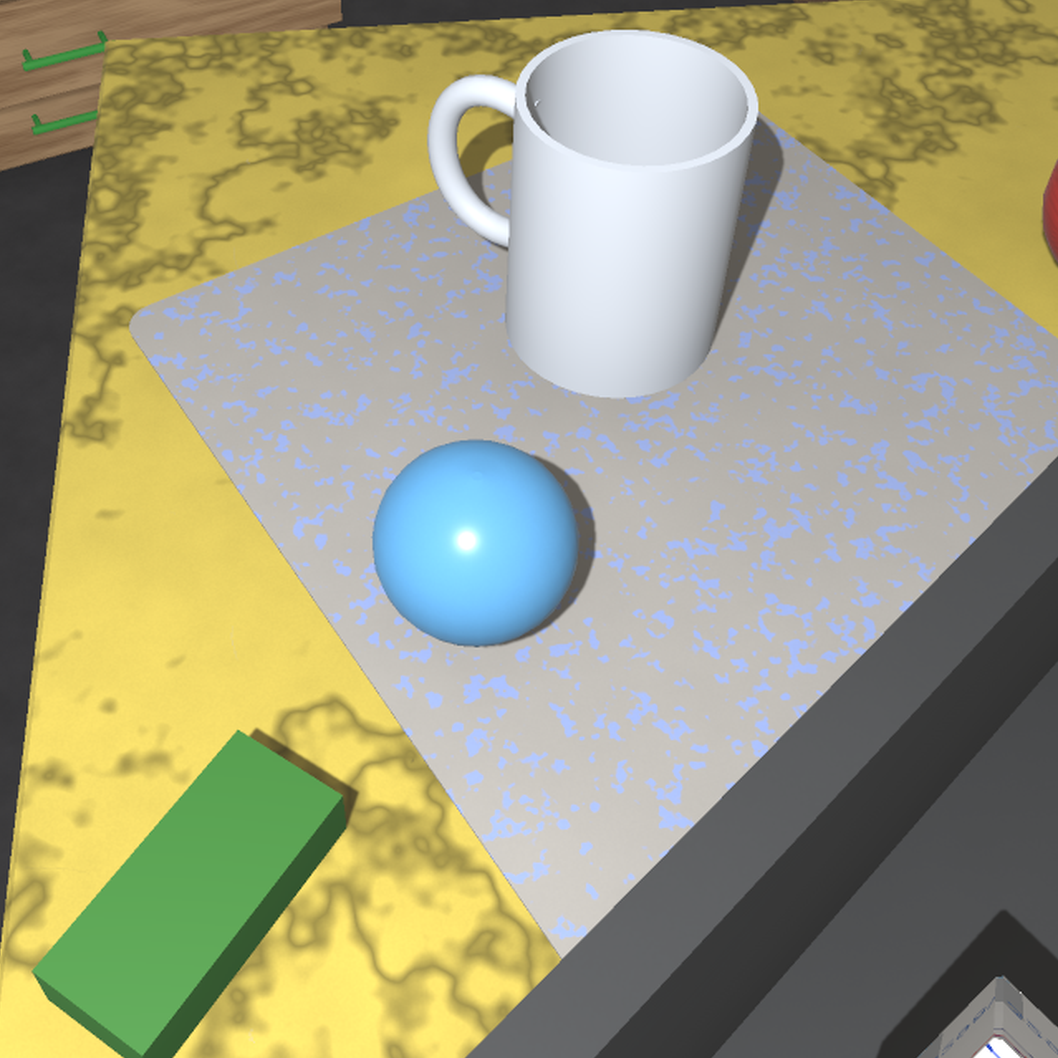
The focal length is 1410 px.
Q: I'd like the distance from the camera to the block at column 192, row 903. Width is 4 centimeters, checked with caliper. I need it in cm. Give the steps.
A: Real size ≈ 4.0 cm (as stated)
Edge pixels: (134, 852), (257, 945)
Size in the image = √((257 - 134)² + (945 - 852)²) = 154 px
Depth = focal length · real size / size in the image = 1410 · 4.0 / 154 = 36.6 cm
